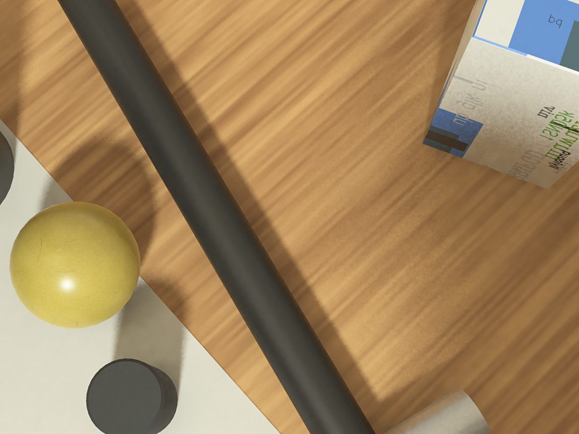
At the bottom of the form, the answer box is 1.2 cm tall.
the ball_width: 5.5 cm
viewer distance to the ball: 35.5 cm
